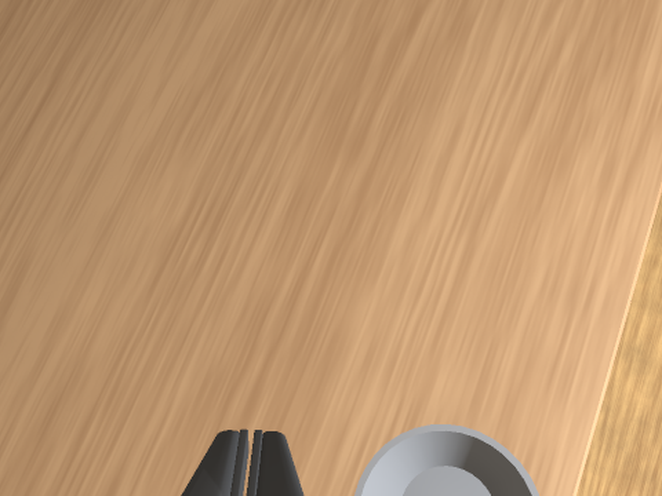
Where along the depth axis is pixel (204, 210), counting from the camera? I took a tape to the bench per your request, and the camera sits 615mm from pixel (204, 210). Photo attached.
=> Depth: 615mm.
